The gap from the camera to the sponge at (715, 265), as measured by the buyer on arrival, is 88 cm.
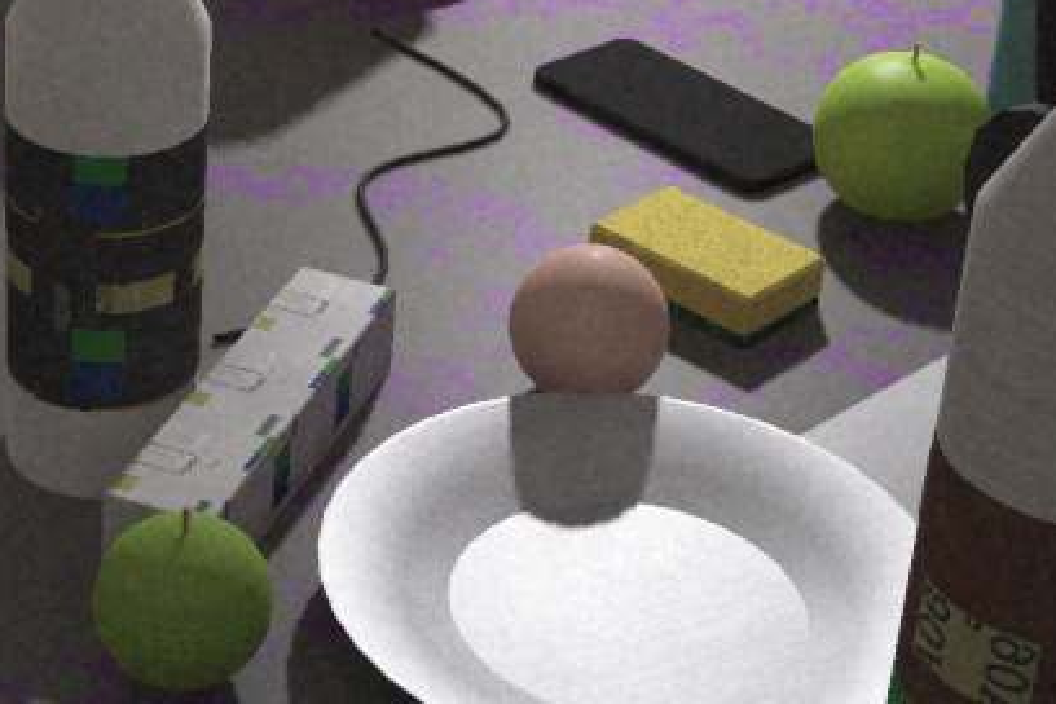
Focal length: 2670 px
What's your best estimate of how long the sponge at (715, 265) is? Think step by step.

Distance from the camera = 88.0 cm (from the question)
Opposite edges: (602, 220), (807, 314)
Apparent span = sqrt((807 - 602)**2 + (314 - 220)**2) = 226 px
Actual span = distance from the camera * apparent span / focal length = 88.0 * 226 / 2670 = 7.4 cm
